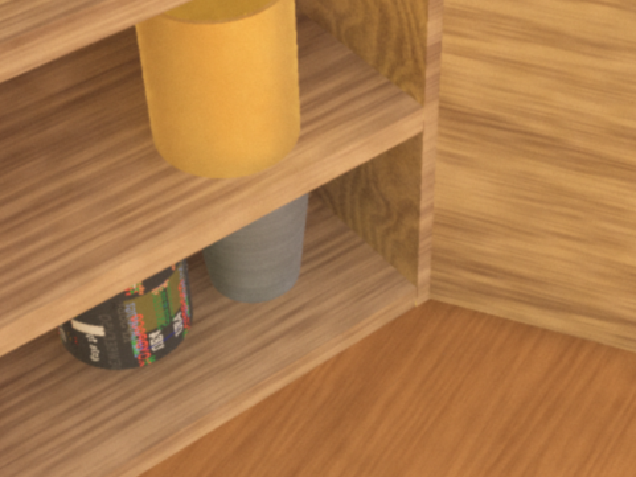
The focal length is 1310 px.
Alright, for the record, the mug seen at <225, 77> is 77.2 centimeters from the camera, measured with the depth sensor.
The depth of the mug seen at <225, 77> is 77.2 centimeters.
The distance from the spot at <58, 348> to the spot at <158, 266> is 20.4 centimeters.
